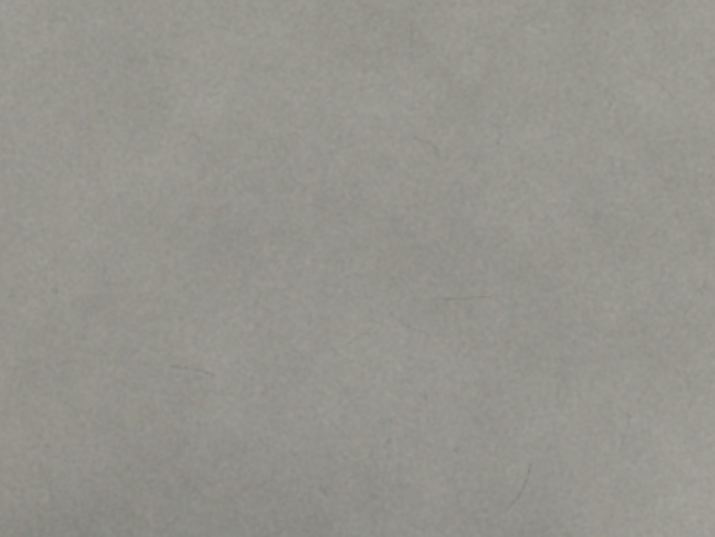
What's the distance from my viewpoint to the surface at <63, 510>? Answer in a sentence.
The camera sees the surface at <63, 510> at a depth of 0.912 m.
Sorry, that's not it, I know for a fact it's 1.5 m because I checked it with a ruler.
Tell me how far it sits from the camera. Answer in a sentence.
The surface at <63, 510> is at a depth of 1.5 m.
